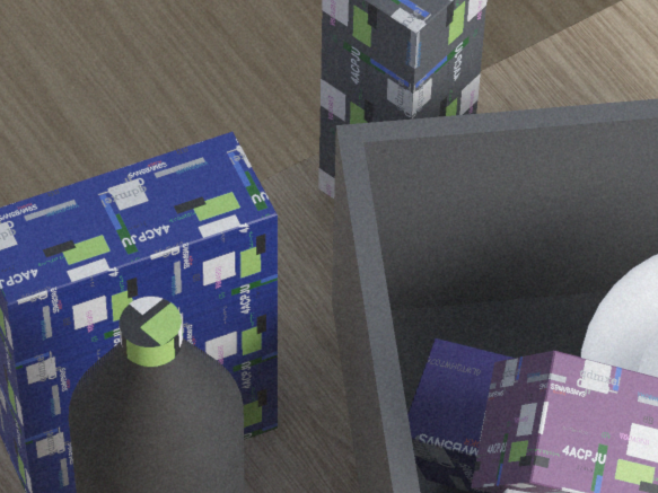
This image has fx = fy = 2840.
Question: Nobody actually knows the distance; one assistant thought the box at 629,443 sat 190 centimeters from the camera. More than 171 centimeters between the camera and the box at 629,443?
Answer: No

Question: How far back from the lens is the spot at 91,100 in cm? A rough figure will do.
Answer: 298 centimeters

